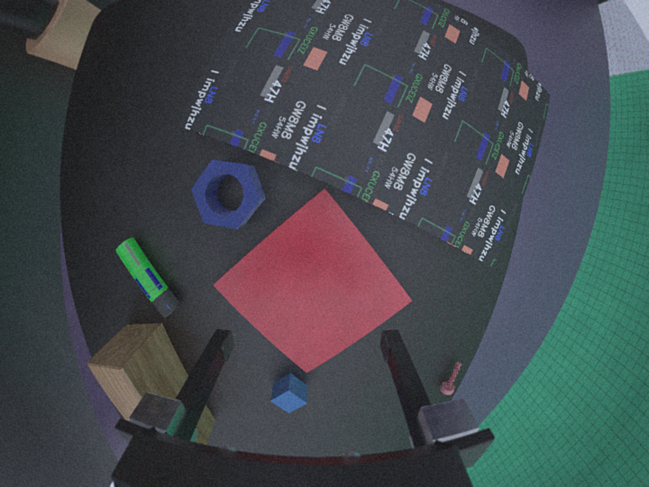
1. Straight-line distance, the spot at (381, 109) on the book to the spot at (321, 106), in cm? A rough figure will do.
3cm.
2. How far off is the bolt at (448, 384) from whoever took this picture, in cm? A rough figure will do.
20cm.
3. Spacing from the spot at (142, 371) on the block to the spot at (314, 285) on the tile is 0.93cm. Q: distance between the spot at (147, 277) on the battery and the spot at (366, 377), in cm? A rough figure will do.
20cm.
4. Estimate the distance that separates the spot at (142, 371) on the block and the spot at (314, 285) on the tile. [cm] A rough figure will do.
It looks closer to 15cm, so I'd double-check that 0.93cm.
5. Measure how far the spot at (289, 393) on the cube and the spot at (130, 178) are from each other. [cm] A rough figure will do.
21cm.
